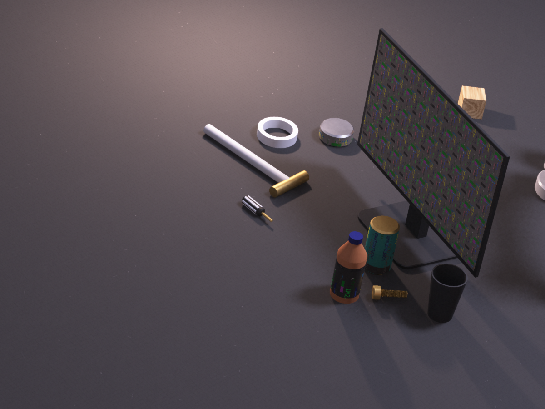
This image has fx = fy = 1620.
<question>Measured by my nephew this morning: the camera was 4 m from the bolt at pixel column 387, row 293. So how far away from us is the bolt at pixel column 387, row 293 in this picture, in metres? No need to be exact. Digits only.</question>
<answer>4</answer>
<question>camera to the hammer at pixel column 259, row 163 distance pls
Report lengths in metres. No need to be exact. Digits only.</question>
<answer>4.4</answer>
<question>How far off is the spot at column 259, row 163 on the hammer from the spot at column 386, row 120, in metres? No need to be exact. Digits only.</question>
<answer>0.4</answer>
